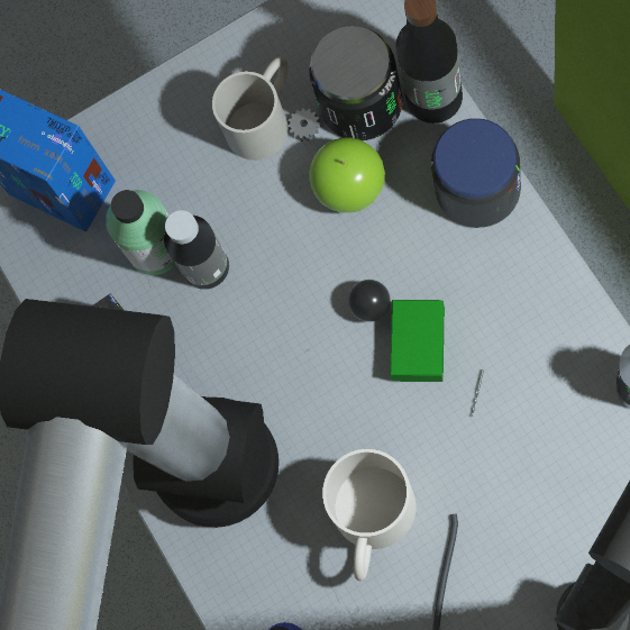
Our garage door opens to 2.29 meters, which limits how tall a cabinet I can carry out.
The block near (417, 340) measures 0.05 meters across.
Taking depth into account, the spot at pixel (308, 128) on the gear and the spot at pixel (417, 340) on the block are 0.26 meters apart.
